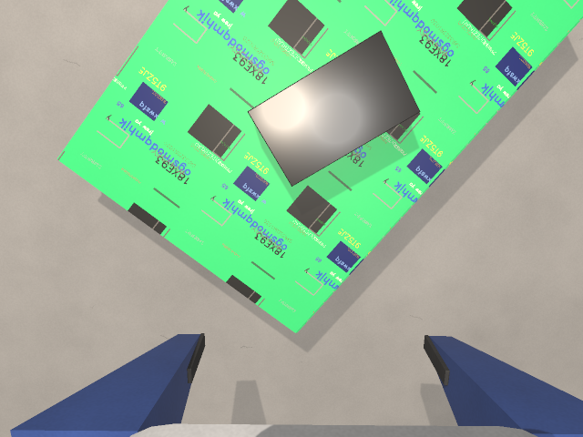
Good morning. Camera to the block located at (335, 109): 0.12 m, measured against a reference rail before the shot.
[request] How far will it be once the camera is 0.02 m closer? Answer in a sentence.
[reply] It works out to 0.1 m.
